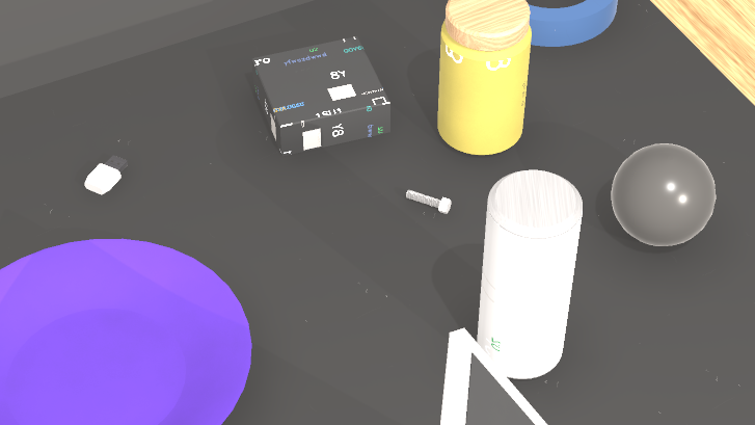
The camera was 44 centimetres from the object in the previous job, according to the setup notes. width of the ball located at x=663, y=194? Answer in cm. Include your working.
Distance from the camera ≈ 97.1 cm
Opposite edges: (612, 194), (715, 194)
Span in the image = 715 − 612 = 103 px
Focal length ≈ 1520 px
Physical span = distance from the camera × span in the image / focal length = 97.1 × 103 / 1520 = 6.6 cm
